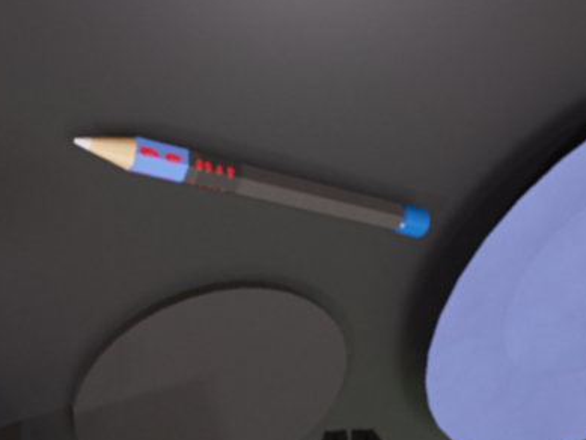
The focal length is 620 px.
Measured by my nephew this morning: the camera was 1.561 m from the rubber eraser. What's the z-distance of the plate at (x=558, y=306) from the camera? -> 0.252 m.
